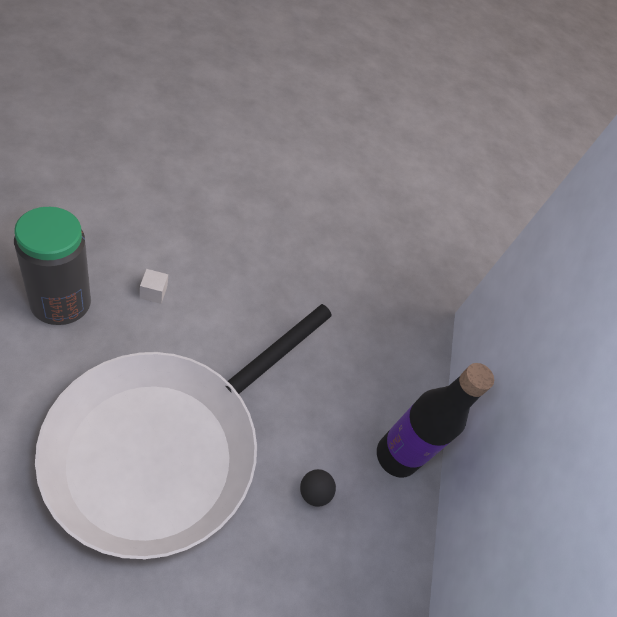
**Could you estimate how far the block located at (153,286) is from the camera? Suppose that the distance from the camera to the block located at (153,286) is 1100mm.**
1100mm

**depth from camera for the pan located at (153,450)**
971mm

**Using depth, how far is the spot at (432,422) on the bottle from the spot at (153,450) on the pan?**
449mm

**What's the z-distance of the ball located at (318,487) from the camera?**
950mm

